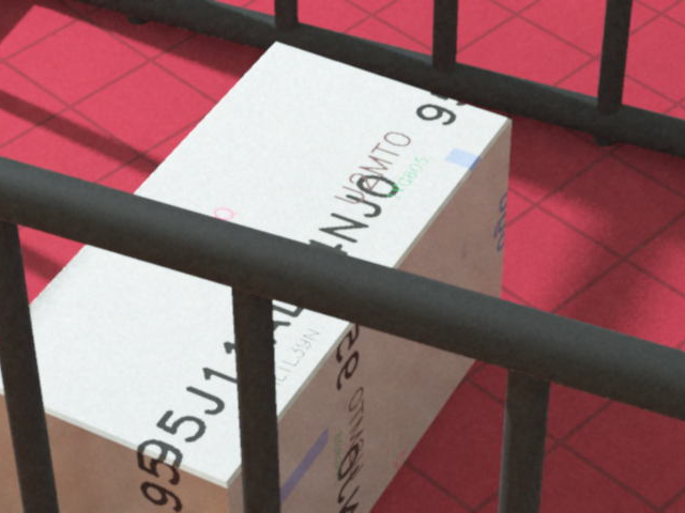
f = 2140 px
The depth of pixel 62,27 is 65 cm.
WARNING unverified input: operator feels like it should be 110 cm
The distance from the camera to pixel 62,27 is 65 cm.
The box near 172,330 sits 45 cm from the camera.
